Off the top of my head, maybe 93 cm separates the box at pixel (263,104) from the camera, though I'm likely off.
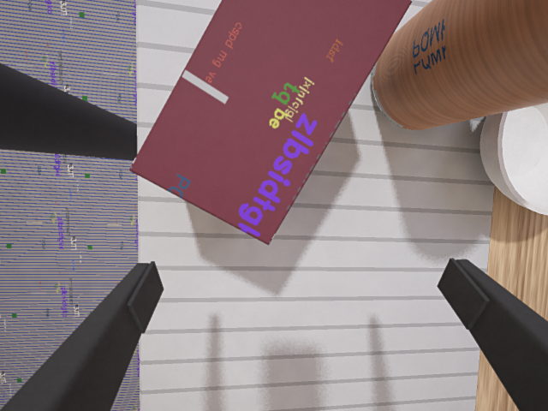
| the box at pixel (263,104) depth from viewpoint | 9 cm |
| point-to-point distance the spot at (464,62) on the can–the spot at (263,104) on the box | 8 cm |
